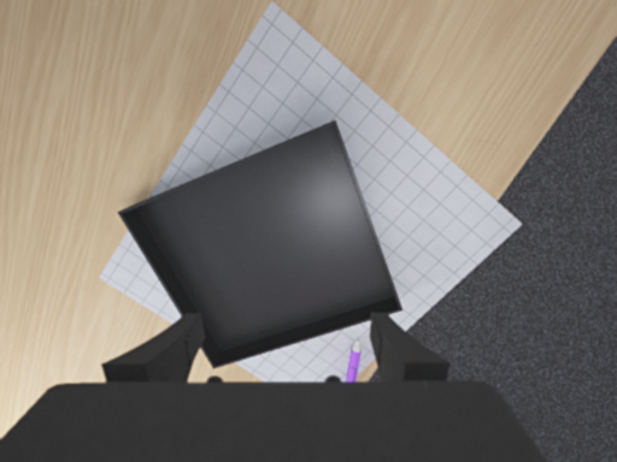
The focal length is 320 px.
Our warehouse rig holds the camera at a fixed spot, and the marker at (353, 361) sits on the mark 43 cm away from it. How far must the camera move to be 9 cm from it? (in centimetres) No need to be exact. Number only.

34

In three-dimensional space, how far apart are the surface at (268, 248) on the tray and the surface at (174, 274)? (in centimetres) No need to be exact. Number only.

13

